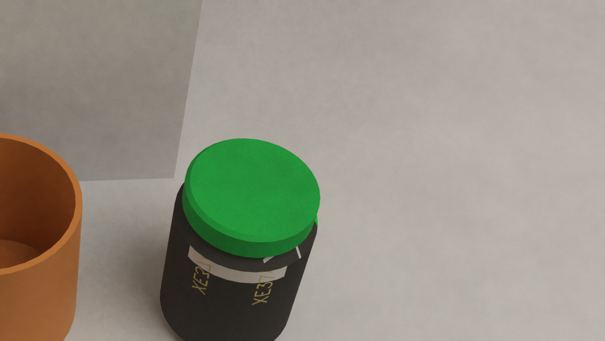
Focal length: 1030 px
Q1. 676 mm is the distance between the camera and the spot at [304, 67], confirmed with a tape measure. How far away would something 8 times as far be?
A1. 5408 mm

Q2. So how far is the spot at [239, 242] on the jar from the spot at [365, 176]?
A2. 185 mm

